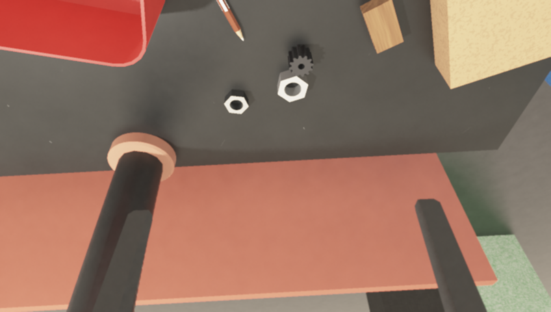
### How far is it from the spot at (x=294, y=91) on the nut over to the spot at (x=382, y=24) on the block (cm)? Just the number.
12.1

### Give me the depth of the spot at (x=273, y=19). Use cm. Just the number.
35

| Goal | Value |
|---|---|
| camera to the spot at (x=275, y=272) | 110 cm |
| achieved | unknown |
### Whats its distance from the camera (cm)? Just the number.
57.3

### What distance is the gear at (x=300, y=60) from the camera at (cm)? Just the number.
36

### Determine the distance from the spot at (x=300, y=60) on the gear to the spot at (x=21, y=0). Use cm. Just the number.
26.7

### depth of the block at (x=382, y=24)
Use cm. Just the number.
34.1

